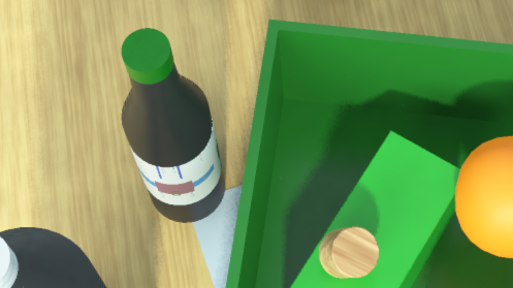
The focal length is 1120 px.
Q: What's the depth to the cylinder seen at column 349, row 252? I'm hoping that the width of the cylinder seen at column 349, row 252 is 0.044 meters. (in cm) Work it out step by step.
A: Actual span ≈ 3.9 cm
Endpoints: (319, 252), (378, 252)
Span in pixels = 378 - 319 = 59 px
Depth = focal length * actual span / span in pixels = 1120 * 3.9 / 59 = 74.0 cm
